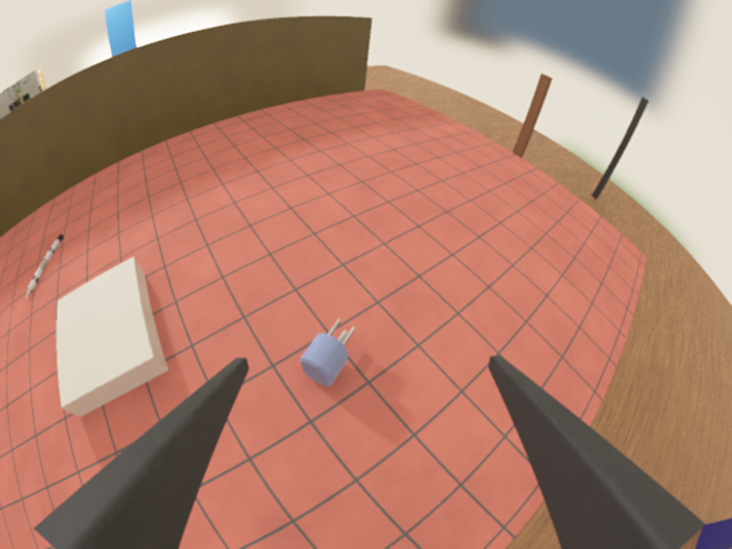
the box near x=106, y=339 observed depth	17.8 cm.
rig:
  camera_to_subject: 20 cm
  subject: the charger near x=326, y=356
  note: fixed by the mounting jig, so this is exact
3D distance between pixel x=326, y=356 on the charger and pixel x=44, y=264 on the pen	44.5 cm.
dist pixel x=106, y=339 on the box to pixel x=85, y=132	56.6 cm.
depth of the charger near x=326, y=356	20 cm.
